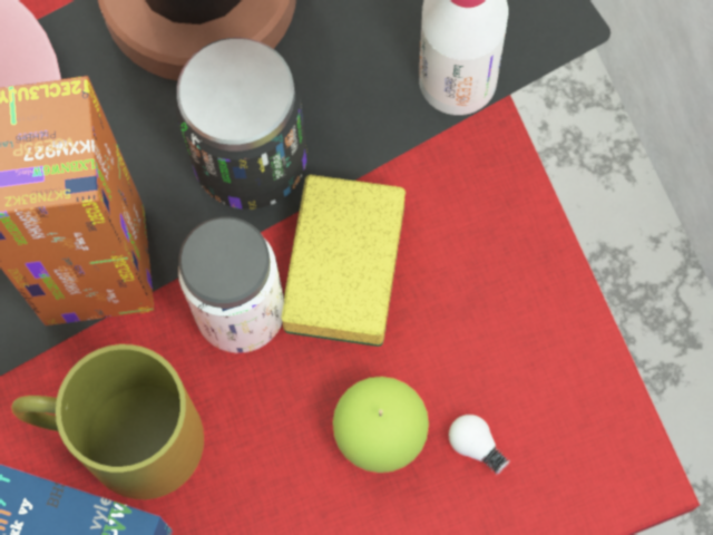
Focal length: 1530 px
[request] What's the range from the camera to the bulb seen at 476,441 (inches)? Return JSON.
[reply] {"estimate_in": 38.6}
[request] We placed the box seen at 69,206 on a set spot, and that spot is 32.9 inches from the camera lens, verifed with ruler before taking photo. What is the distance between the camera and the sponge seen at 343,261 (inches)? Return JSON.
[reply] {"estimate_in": 39.8}
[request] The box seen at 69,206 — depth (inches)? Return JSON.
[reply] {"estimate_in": 32.9}
